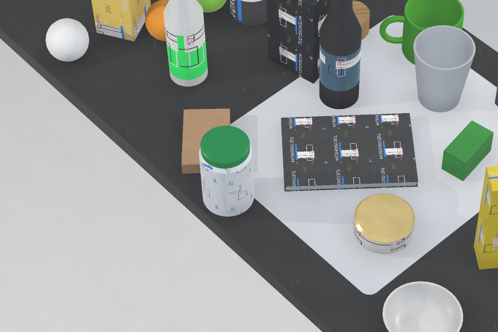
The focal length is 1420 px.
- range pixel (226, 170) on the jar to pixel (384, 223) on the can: 0.8 ft.
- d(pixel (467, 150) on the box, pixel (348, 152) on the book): 0.6 ft.
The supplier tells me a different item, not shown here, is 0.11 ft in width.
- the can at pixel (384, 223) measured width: 0.3 ft.
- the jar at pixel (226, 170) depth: 6.3 ft.
